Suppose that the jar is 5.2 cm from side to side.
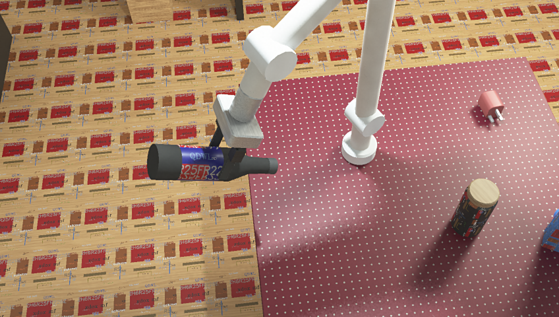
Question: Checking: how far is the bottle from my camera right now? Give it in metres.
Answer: 0.866 m.

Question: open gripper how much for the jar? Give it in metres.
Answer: 0.052 m.

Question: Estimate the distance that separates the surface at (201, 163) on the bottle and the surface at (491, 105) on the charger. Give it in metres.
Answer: 0.624 m.

